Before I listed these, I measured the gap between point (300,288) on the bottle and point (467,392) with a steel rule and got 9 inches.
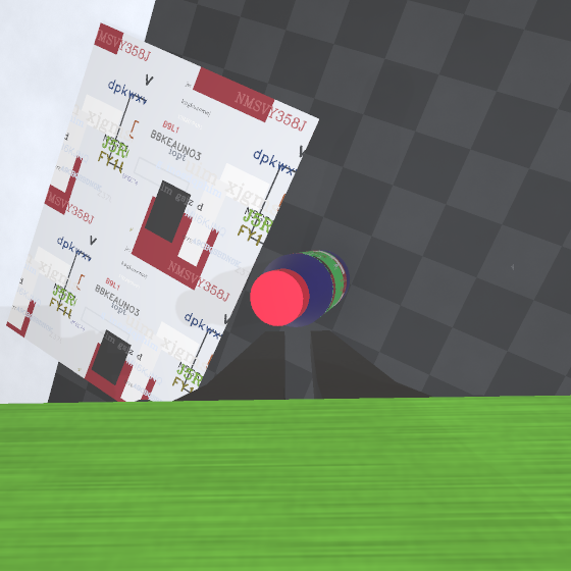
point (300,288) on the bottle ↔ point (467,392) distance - 9 inches.
